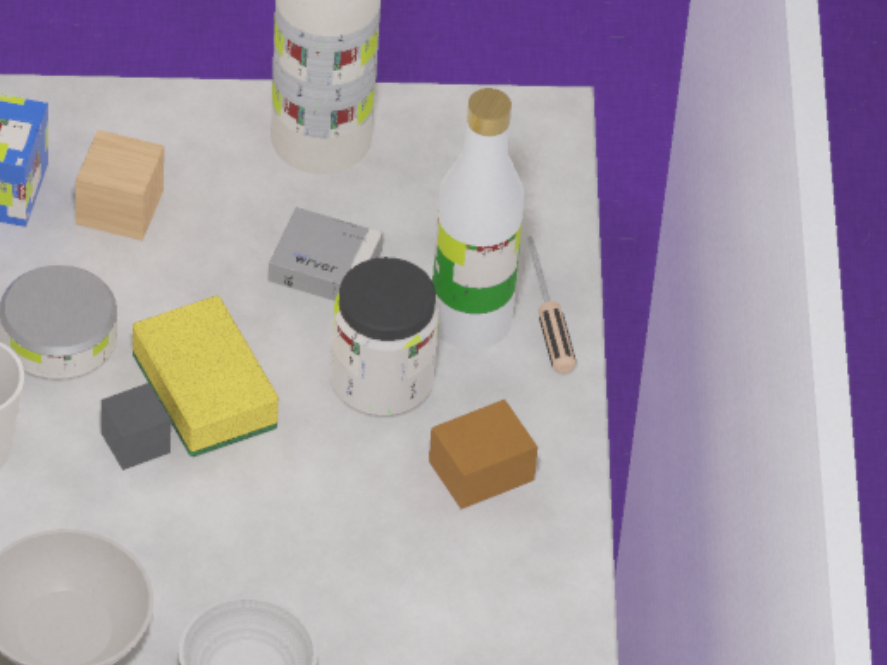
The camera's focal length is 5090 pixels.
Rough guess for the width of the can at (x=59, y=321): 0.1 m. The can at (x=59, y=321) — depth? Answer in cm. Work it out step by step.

Actual size ~ 8.3 cm
Endpoints: (0, 322), (116, 322)
Size in the image = 116 - 0 = 116 px
Depth = focal length * actual size / size in the image = 5090 * 8.3 / 116 = 364.2 cm
